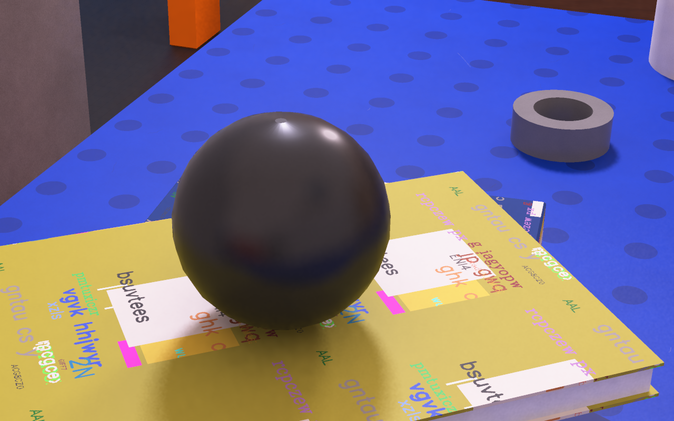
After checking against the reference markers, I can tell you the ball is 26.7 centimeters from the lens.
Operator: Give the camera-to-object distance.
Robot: 26.7 centimeters
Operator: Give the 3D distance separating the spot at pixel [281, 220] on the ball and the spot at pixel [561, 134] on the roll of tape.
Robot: Roughly 34.7 centimeters
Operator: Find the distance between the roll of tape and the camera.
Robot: Roughly 58.9 centimeters
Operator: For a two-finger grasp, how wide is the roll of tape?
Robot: Roughly 4.9 centimeters
